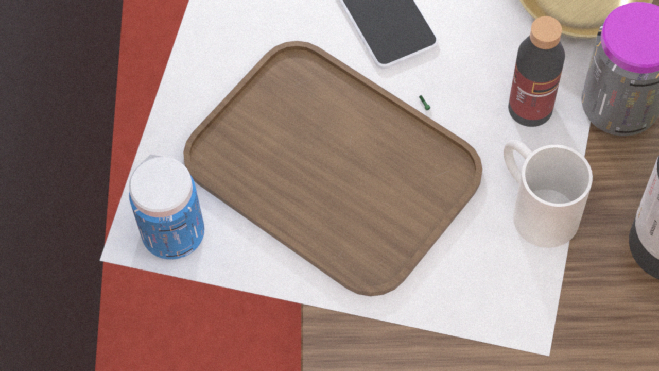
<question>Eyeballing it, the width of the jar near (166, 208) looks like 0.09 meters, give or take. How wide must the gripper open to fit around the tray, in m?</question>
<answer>0.28</answer>
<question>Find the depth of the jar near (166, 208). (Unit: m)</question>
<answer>1.34</answer>
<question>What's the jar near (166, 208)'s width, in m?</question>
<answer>0.06</answer>
